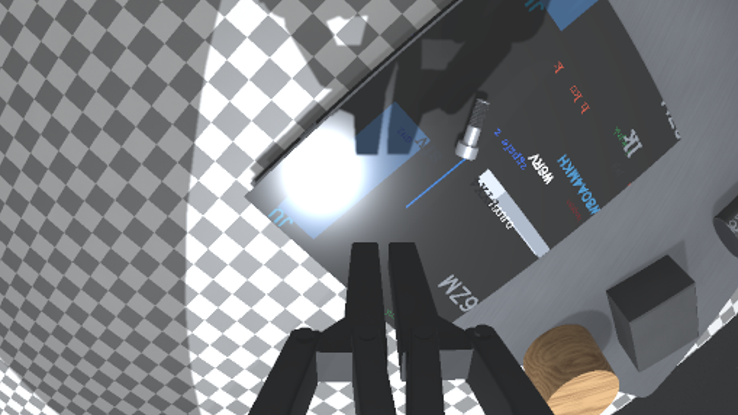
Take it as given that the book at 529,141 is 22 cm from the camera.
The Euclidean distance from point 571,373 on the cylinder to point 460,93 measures 18 cm.
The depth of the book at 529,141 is 22 cm.
